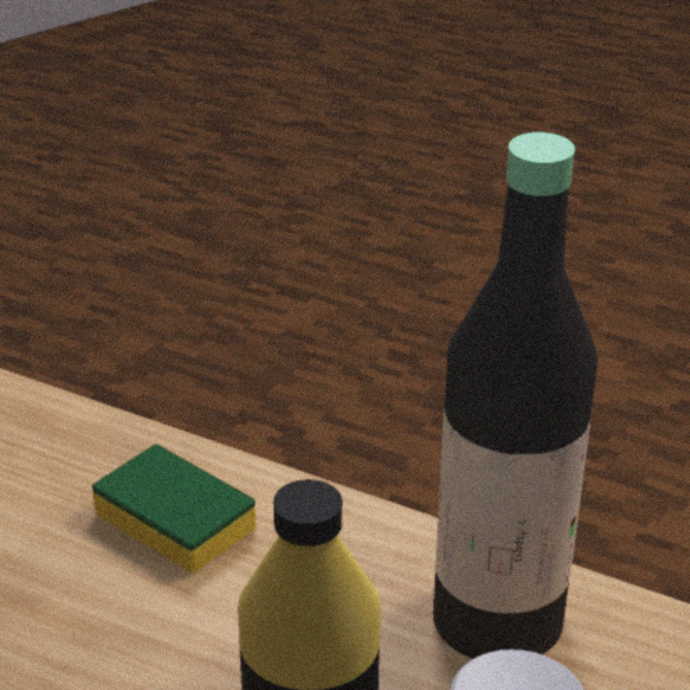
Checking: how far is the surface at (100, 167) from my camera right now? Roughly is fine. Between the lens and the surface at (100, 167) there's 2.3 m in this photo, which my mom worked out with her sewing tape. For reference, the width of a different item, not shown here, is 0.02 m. The z-distance from the camera to the surface at (100, 167) is 2.3 m.
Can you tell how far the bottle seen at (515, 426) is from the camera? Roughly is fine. The bottle seen at (515, 426) has a depth from the camera of 0.61 m.
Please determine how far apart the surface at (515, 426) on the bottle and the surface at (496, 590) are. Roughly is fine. Measured point to point, the surface at (515, 426) on the bottle and the surface at (496, 590) are 0.09 m apart.
